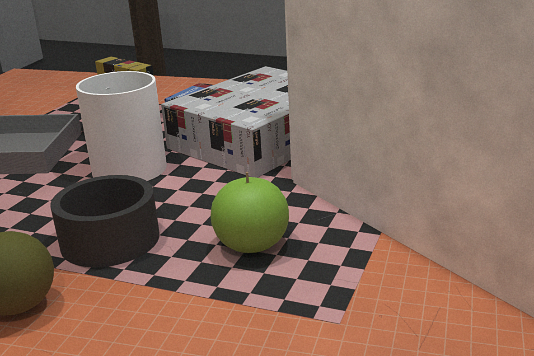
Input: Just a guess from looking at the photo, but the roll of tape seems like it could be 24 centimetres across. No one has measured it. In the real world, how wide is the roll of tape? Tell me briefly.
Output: Close to 9 centimetres.
